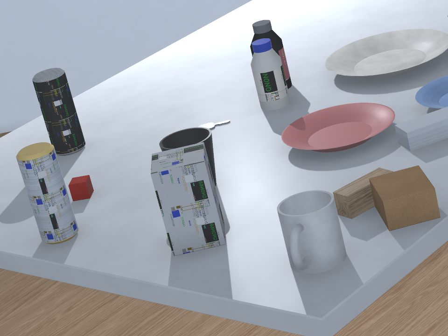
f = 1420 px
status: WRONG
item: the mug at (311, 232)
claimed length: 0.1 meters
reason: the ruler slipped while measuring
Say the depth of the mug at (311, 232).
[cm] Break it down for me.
True size ≈ 10.4 cm
Endpoints: (302, 191), (321, 272)
Size in the image = √((321 − 302)² + (272 − 191)²) = 83 px
Distance from the camera = focal length × true size / size in the image = 1420 × 10.4 / 83 = 177.9 cm
